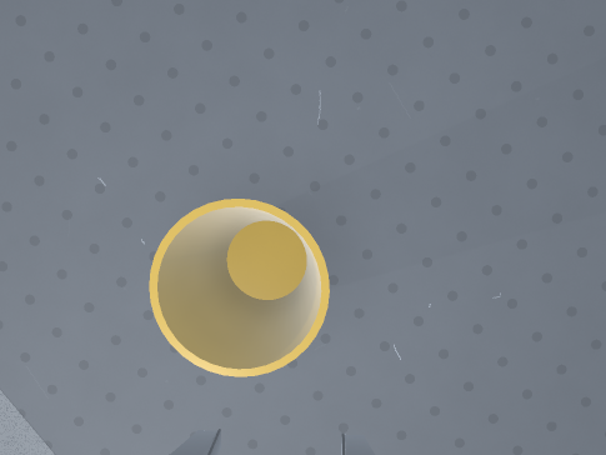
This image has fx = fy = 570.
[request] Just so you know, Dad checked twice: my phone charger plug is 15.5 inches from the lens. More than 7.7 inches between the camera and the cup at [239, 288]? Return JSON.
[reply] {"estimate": true}
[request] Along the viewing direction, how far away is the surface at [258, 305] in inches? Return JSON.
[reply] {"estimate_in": 11}
